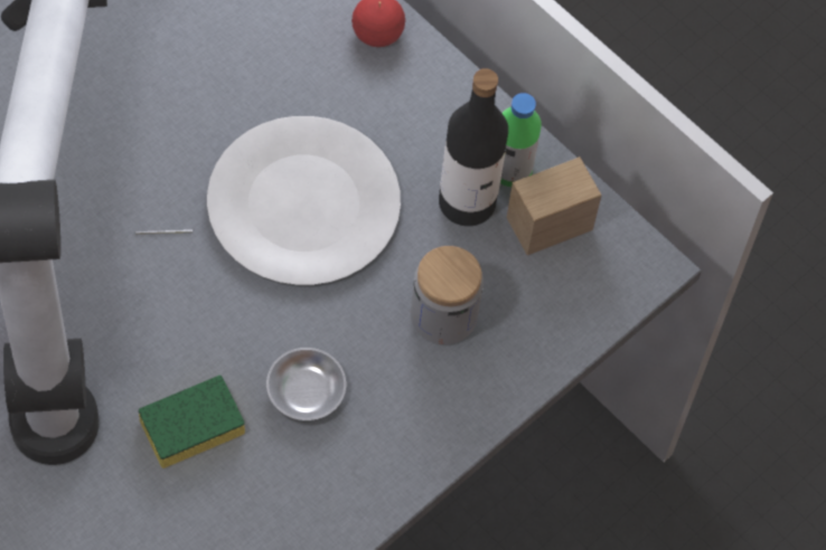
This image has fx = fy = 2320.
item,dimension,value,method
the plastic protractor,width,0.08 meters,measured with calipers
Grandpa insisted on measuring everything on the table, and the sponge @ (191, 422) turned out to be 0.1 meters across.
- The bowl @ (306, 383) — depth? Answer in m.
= 3.6
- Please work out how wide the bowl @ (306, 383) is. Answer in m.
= 0.12
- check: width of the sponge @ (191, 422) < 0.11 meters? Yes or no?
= yes
